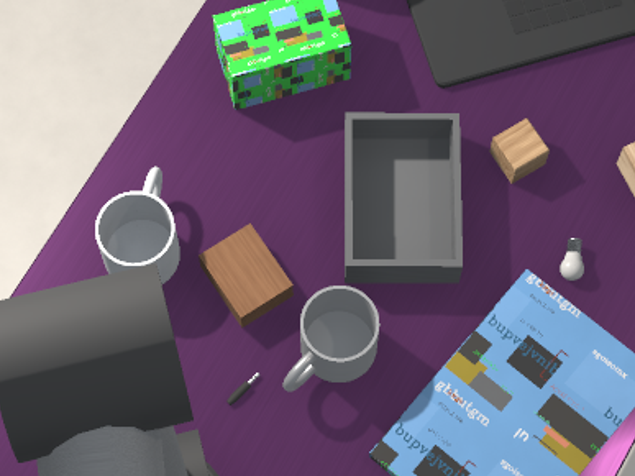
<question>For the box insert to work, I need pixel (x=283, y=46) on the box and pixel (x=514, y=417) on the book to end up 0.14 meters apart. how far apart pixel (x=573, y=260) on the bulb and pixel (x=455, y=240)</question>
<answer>0.12 meters.</answer>
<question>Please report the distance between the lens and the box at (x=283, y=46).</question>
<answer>1.82 meters.</answer>
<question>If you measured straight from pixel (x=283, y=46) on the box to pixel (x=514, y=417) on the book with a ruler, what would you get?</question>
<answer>0.41 meters.</answer>
